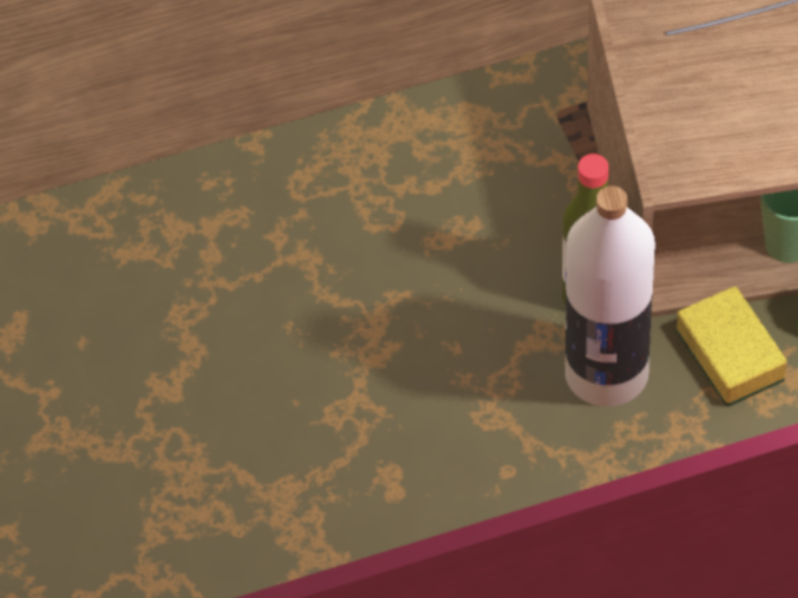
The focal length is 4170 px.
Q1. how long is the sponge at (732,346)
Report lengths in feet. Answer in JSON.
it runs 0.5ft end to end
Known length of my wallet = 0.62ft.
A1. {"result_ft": 0.5}

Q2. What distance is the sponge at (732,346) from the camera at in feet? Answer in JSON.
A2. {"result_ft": 18.6}

